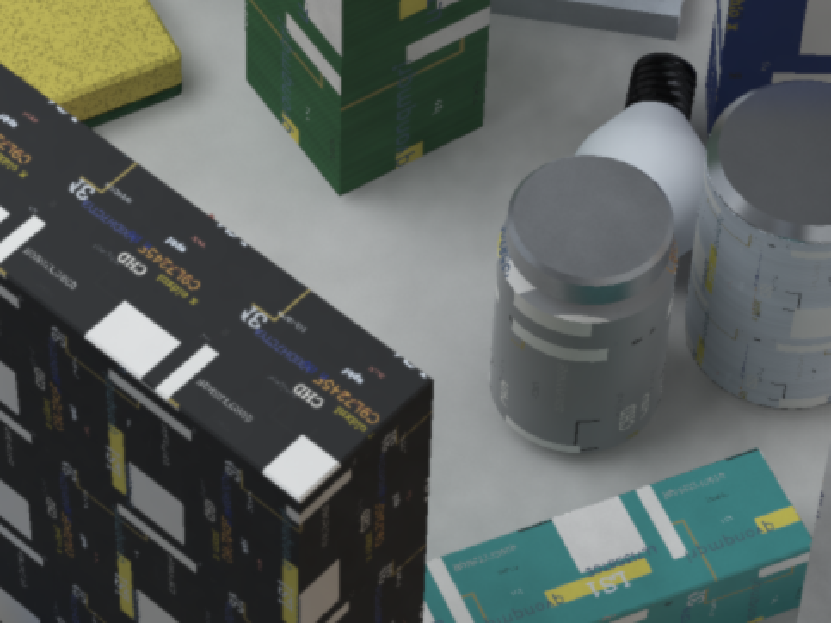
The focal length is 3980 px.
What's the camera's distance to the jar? Approximately 4.6 feet
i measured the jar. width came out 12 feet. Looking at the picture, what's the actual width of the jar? It looks closer to 0.2 feet, so I'd double-check that 12 feet.
